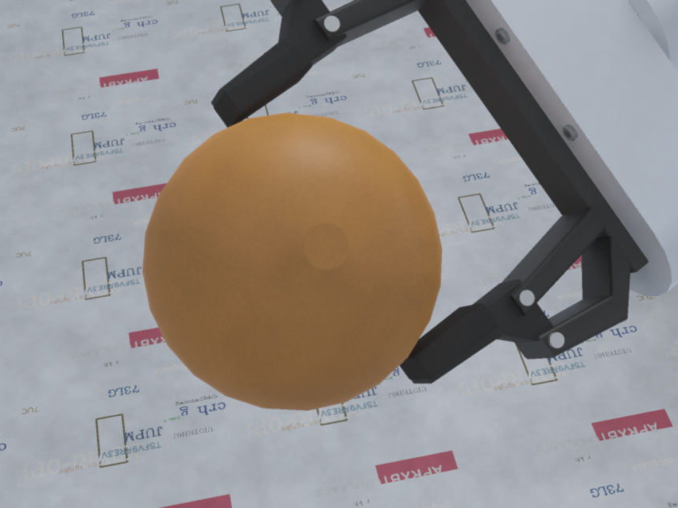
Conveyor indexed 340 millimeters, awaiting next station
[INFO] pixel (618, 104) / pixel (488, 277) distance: 1157 millimeters
